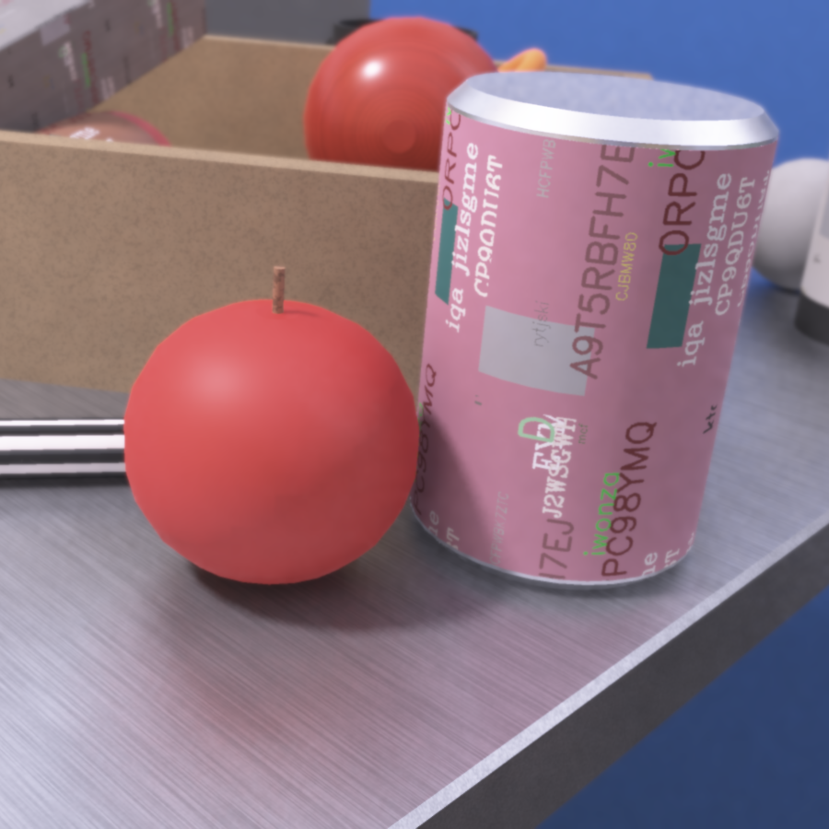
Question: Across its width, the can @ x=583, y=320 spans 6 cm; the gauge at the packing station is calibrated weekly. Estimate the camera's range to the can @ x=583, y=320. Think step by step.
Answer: Actual size ≈ 6.0 cm (given)
Opposite edges: (425, 316), (734, 346)
Size in pixels = √((734 − 425)² + (346 − 316)²) = 310 px
Focal length ≈ 1160 px
Depth = focal length × actual size / size in pixels = 1160 × 6.0 / 310 = 22.5 cm
